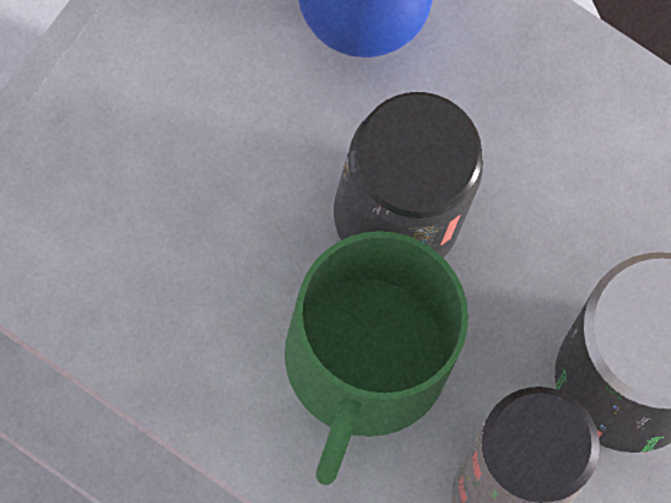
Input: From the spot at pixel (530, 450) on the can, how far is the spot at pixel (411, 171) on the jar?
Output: about 0.14 meters
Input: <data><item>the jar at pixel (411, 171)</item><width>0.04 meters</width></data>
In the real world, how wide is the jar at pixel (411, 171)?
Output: 0.04 meters
